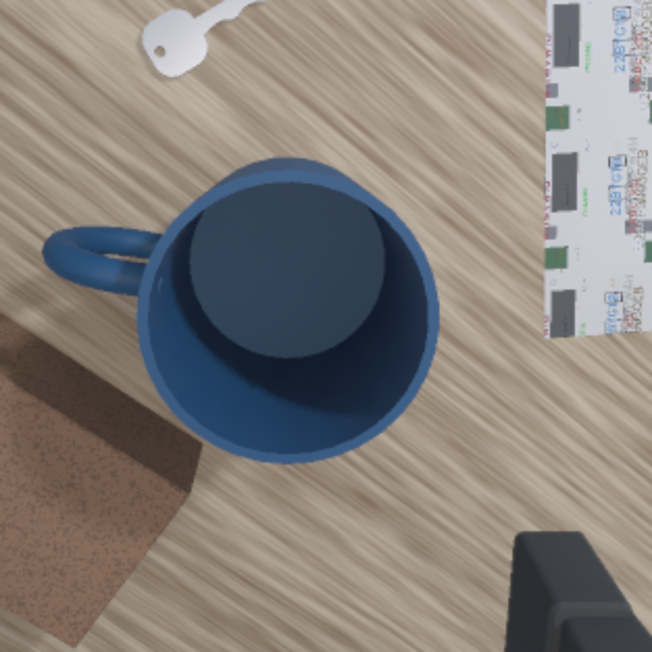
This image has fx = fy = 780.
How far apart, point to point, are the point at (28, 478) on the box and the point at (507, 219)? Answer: Estimated: 7.9 inches.
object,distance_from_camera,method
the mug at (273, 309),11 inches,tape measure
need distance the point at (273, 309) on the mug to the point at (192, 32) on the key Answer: It comes to 3.8 inches.
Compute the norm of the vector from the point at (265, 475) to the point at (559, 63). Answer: Straight line: 7.2 inches.
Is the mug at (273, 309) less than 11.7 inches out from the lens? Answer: yes
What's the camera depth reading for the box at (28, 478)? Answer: The camera is 9.7 inches from the box at (28, 478).
